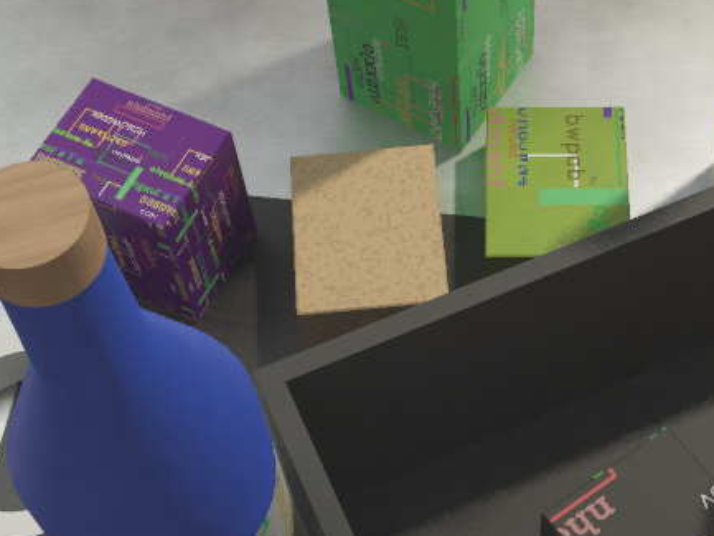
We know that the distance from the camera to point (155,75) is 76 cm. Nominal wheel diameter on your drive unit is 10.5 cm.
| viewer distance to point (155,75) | 76 cm |
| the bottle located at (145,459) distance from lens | 40.5 cm |
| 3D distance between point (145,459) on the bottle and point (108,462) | 1 cm |
